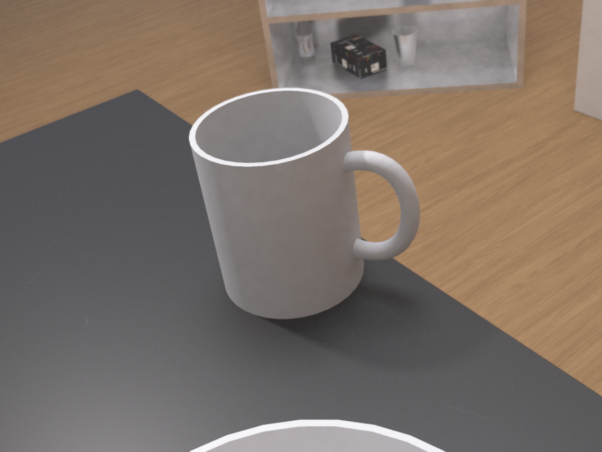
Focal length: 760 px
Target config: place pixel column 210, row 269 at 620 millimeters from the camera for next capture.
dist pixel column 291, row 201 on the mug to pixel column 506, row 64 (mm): 1927
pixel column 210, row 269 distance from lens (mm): 460
